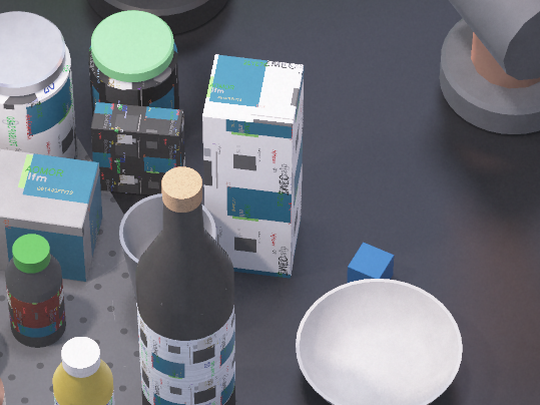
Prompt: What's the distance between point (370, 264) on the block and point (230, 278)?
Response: About 0.8 ft, straight-line.

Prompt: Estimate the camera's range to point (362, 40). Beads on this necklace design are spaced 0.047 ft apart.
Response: The depth is 9.3 ft.

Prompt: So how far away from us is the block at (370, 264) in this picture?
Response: It's about 8.7 ft away.

